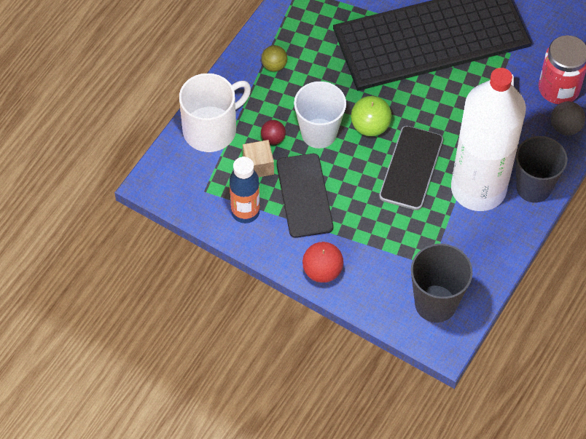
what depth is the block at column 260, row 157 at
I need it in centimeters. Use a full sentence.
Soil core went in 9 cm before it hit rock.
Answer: The depth at the block at column 260, row 157 is 257 cm.
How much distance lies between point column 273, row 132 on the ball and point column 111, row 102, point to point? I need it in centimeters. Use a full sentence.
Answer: The distance from point column 273, row 132 on the ball to point column 111, row 102 is 107 cm.
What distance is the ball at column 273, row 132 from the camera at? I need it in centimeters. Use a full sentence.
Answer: The ball at column 273, row 132 is at a depth of 260 cm.
